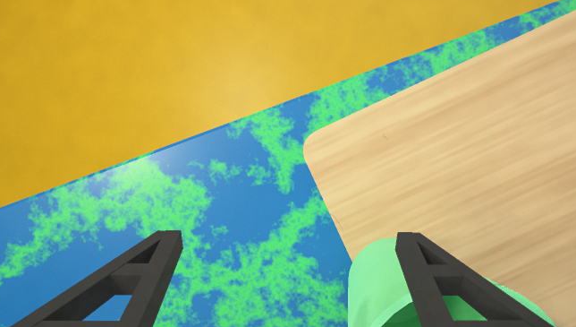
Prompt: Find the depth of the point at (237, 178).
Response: 245 millimetres

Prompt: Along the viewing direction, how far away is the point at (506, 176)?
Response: 236 millimetres

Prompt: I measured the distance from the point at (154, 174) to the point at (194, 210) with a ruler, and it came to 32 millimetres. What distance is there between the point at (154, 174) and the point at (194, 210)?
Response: 32 millimetres

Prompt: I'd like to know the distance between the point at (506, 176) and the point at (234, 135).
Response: 163 millimetres

